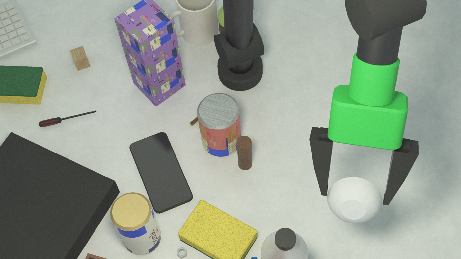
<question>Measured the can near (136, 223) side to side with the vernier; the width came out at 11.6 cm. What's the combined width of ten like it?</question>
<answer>116 cm.</answer>
